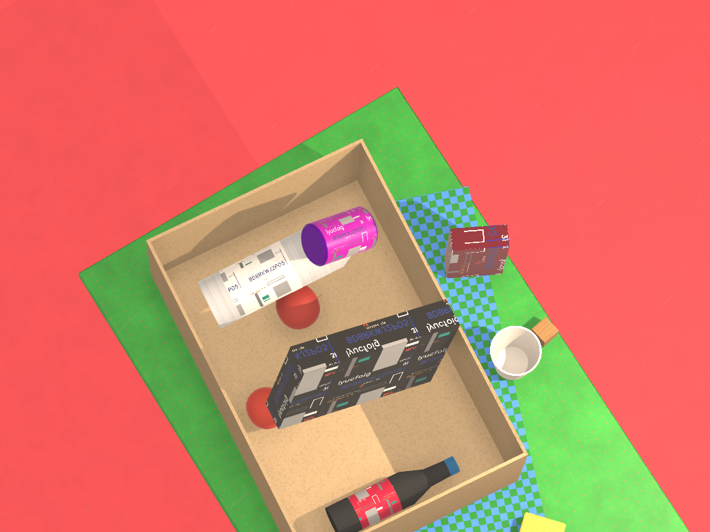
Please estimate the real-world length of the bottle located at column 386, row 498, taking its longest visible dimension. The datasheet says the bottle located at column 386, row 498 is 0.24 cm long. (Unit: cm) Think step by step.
0.24 cm can't be right, so I'll go by the picture.
Depth: about 514.4 cm
Opposite edges: (332, 524), (456, 463)
Size in pixels = sqrt((456 - 332)^2 + (524 - 463)^2) = 138 px
Focal length: about 3080 px
Real size = depth * size in pixels / focal length = 514.4 * 138 / 3080 = 23.0 cm
